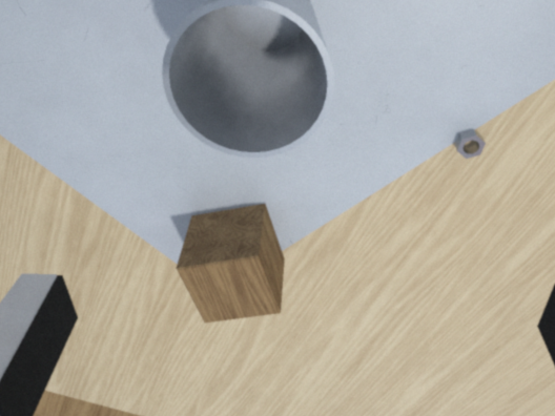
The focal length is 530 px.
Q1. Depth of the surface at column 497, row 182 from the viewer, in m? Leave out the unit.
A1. 0.373

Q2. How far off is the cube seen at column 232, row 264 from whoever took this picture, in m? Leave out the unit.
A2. 0.355

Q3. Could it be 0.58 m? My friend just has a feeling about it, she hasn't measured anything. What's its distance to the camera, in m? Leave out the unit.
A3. 0.355

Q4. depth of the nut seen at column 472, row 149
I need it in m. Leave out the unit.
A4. 0.35

